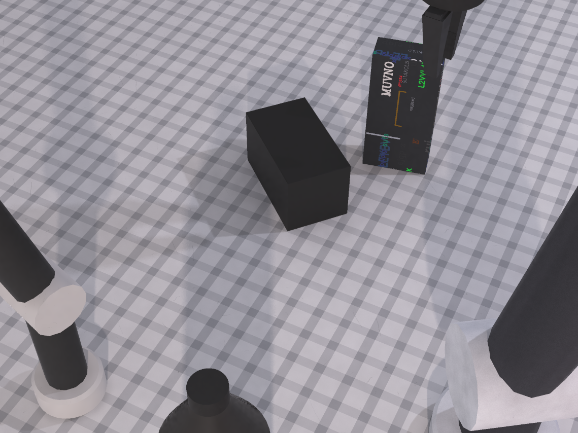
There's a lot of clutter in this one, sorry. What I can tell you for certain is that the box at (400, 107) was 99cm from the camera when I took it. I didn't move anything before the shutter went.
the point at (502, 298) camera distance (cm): 92.5
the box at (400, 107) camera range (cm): 99
